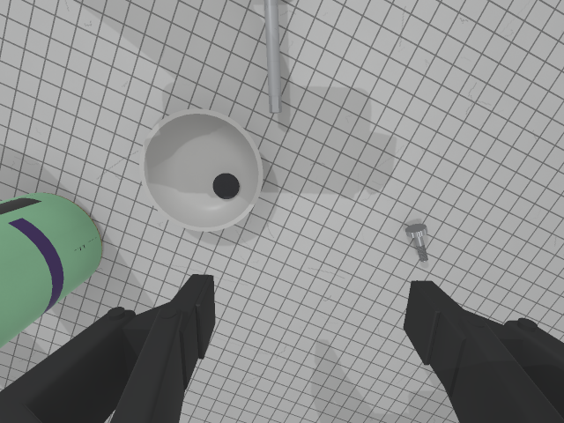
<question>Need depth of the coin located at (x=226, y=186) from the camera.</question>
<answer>Around 21 centimetres</answer>
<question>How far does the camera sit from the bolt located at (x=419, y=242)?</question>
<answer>Around 22 centimetres</answer>
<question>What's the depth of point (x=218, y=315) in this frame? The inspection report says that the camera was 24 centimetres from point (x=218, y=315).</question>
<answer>24 centimetres</answer>
